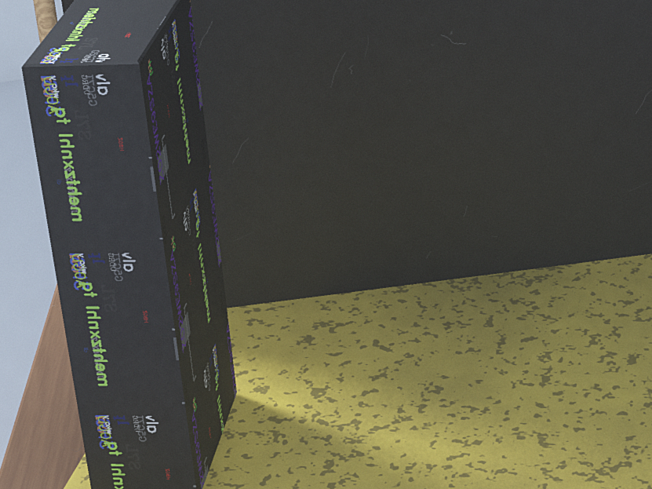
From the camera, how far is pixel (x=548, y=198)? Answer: Roughly 0.834 m.
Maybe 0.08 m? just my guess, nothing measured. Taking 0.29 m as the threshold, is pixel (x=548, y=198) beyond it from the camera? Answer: yes
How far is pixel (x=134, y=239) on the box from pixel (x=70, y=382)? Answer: It comes to 0.162 m.
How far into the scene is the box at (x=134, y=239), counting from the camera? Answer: I'd estimate 0.651 m.
